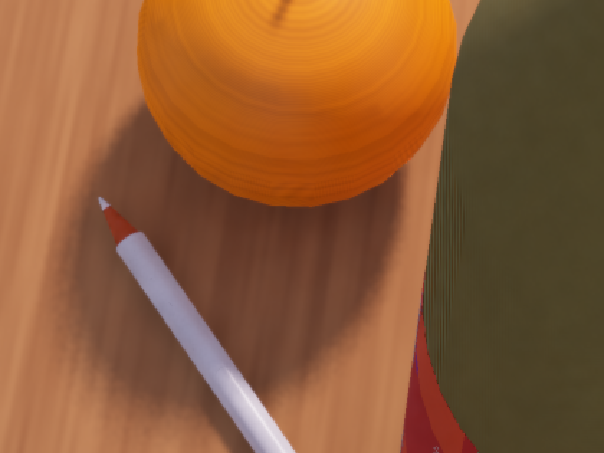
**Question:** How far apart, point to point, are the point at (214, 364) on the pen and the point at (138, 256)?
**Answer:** roughly 0.032 m

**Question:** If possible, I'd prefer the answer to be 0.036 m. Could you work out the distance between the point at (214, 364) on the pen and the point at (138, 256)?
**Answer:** roughly 0.032 m

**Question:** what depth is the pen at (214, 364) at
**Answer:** roughly 0.695 m

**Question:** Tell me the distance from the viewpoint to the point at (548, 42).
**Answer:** roughly 0.448 m

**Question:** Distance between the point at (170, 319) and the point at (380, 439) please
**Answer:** roughly 0.056 m

